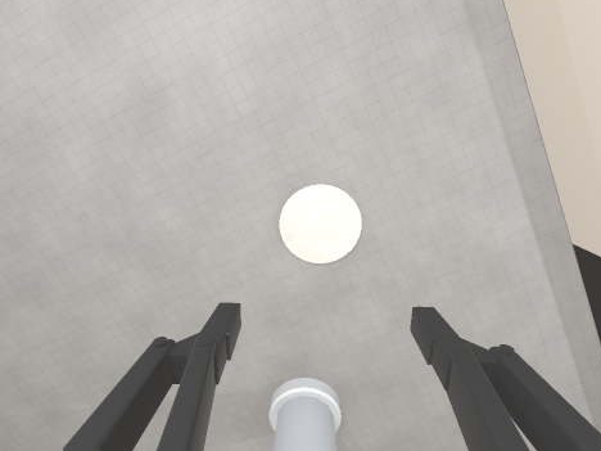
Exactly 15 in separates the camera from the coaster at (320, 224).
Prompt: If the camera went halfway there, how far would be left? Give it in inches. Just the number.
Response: 7.5

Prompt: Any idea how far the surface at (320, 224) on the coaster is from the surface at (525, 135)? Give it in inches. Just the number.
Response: 8.8

